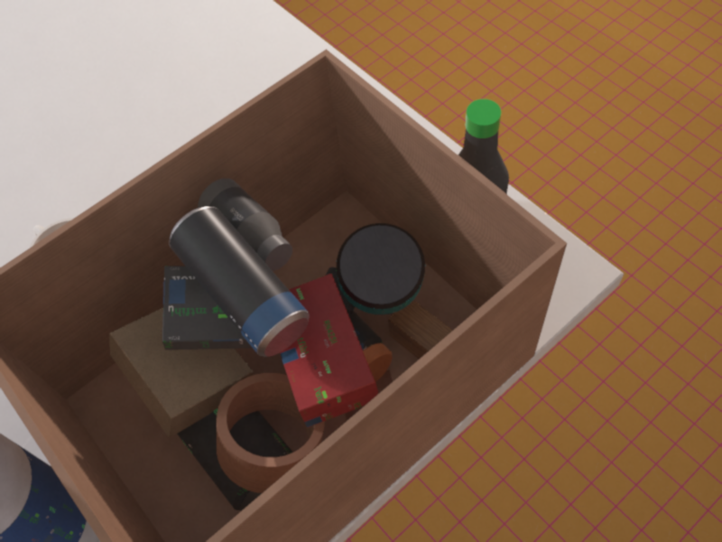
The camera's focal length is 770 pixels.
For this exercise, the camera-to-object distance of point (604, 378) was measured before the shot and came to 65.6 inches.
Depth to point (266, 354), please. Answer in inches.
Approximately 27.7 inches
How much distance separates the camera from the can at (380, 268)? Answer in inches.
Approximately 32.2 inches
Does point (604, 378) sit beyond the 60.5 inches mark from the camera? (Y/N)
Y
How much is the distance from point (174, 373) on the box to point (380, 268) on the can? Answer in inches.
Approximately 9.3 inches
